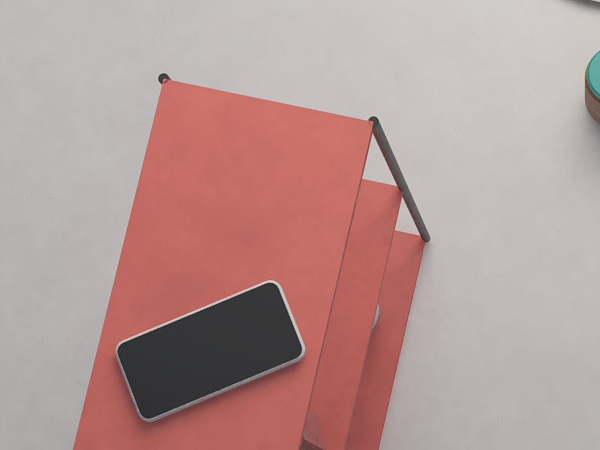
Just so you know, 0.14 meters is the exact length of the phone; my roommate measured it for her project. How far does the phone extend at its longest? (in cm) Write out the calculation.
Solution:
True size ≈ 14.0 cm (from the question)
No estimate is needed, so the answer is 14.0 cm.
